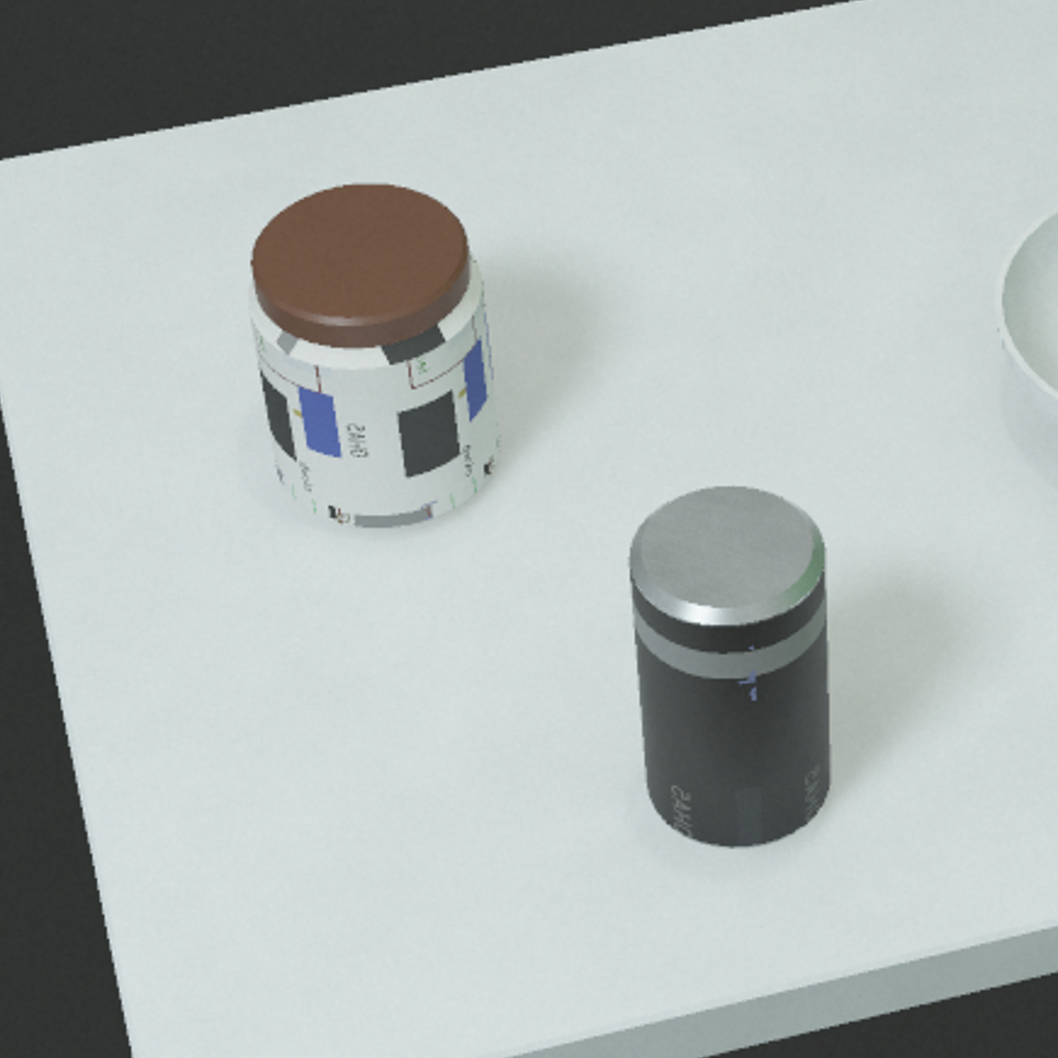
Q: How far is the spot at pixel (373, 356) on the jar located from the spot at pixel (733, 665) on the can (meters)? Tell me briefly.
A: 0.21 meters
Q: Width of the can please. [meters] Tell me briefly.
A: Just about 0.06 meters.
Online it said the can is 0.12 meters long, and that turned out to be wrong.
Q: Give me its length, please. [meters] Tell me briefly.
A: About 0.13 meters, I think.
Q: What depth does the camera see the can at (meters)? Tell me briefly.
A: Around 1.24 meters.
